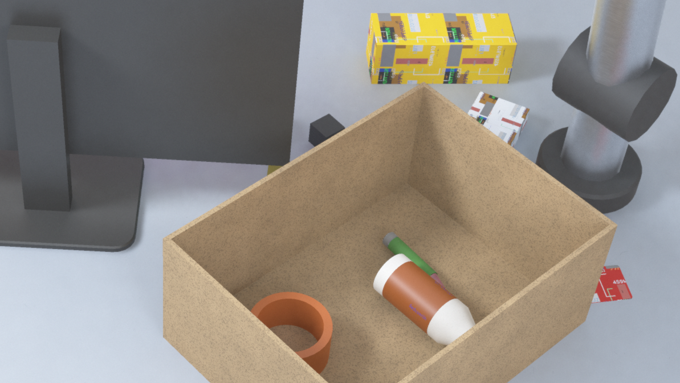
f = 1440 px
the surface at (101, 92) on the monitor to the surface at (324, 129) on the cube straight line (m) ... 0.33
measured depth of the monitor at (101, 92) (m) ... 1.65
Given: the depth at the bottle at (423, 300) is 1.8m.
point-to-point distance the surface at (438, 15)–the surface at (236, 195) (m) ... 0.58
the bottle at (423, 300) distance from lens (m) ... 1.8
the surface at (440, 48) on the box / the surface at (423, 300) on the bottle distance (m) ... 0.47
